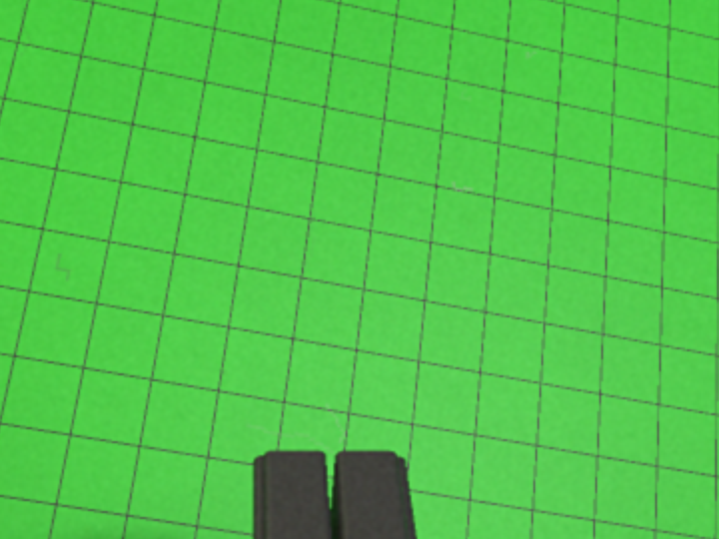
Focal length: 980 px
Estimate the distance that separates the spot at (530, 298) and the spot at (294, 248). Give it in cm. It comes to 5.2 centimeters.
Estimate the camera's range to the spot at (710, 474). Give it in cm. Maybe 21.1 centimeters.
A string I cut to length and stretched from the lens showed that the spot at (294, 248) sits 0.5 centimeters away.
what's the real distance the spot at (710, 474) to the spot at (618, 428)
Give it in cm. roughly 2.2 centimeters
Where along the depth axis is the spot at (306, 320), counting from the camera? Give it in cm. The depth is 20 centimeters.
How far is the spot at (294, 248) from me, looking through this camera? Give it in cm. I think there's been a mix-up: it looks like 20.5 centimeters, not 0.5 centimeters.
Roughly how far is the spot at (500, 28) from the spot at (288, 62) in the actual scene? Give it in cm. They're about 5.2 centimeters apart.
